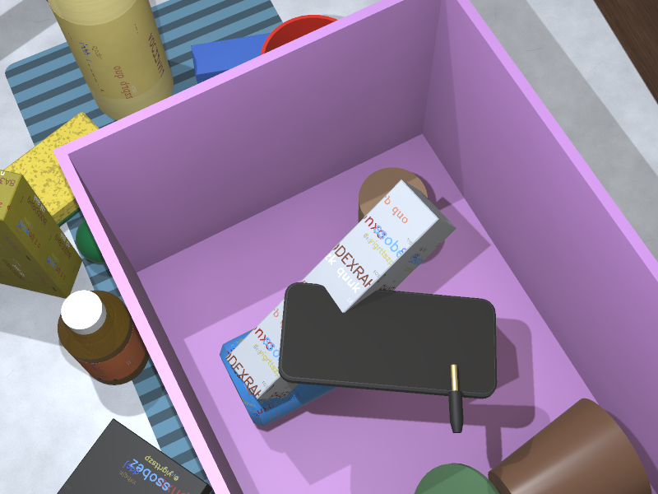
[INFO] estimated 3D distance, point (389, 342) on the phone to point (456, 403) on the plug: 60 millimetres.
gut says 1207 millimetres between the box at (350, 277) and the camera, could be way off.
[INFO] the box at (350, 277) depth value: 646 millimetres.
